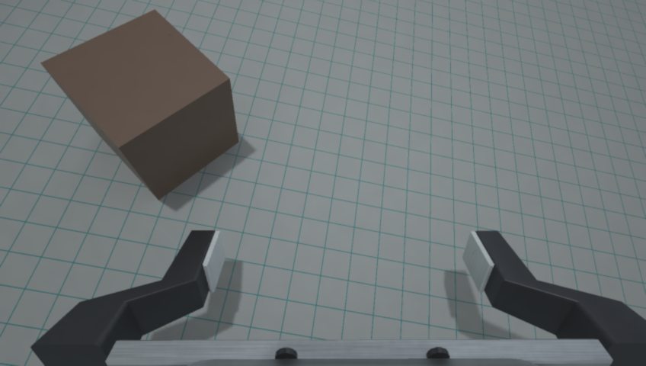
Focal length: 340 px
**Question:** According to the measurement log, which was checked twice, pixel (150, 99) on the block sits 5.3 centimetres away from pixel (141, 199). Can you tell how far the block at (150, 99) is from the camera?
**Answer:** 12.3 centimetres

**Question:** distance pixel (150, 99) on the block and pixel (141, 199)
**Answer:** 5.3 centimetres

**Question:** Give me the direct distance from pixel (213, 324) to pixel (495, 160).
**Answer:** 16.8 centimetres

